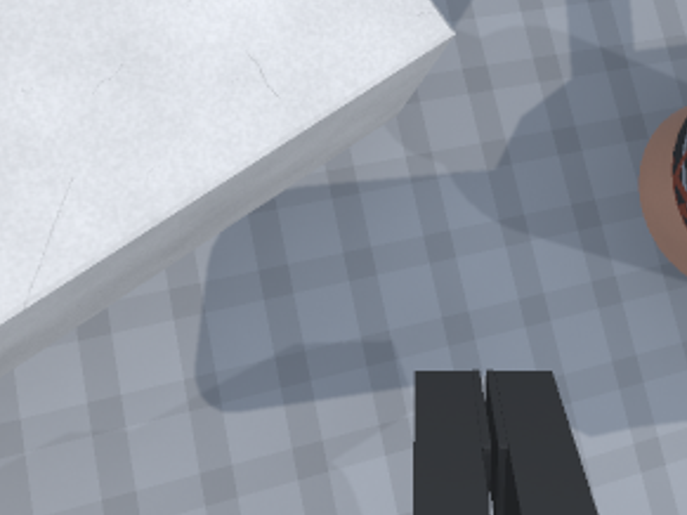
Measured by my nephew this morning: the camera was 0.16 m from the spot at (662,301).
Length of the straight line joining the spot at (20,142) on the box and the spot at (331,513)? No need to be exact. 0.09 m.
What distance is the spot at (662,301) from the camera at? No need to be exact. 0.16 m.
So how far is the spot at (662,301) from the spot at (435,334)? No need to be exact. 0.05 m.
